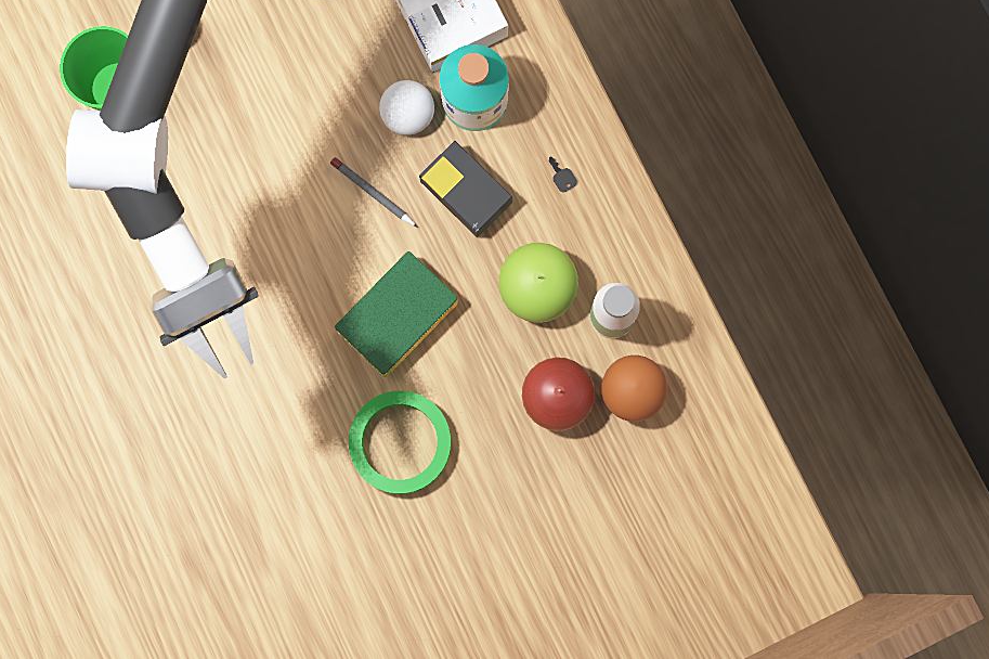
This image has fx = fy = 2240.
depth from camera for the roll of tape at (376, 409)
2.26 m
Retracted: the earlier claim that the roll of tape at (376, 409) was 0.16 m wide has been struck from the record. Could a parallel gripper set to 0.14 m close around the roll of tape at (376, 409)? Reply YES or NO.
YES
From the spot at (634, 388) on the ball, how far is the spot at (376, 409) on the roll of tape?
0.26 m
